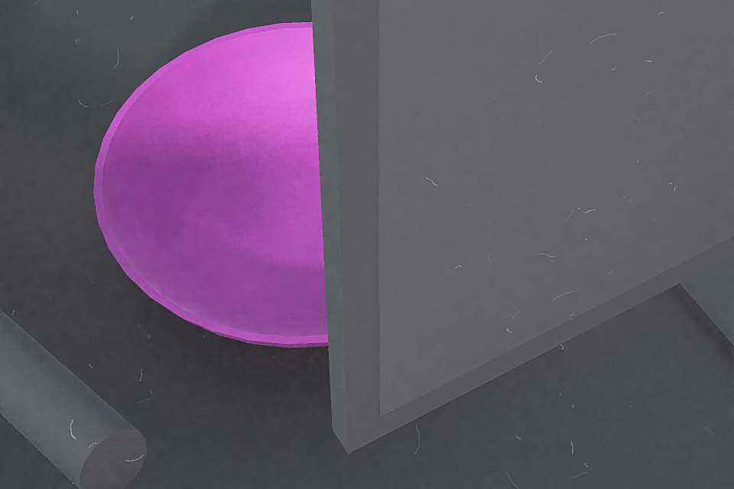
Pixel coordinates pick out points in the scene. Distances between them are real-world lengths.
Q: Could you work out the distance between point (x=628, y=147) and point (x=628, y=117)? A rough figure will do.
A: 0.01m
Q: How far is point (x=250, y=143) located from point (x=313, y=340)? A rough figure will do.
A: 0.12m
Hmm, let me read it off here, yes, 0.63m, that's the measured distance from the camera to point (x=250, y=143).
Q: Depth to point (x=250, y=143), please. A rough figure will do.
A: 0.63m
